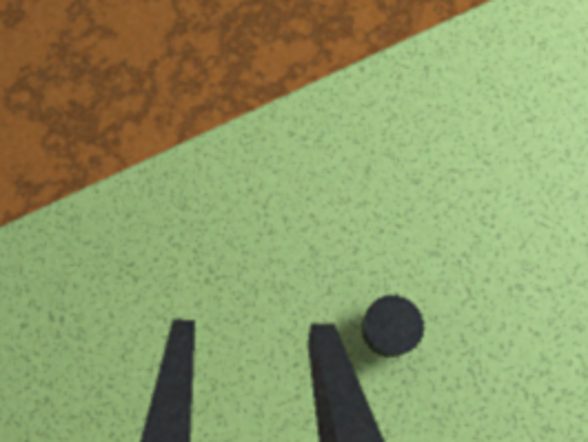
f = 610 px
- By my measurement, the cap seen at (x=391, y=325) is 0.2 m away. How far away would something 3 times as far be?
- 0.6 m
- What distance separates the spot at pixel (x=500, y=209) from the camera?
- 0.23 m
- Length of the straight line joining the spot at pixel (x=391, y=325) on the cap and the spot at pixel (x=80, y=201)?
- 0.126 m
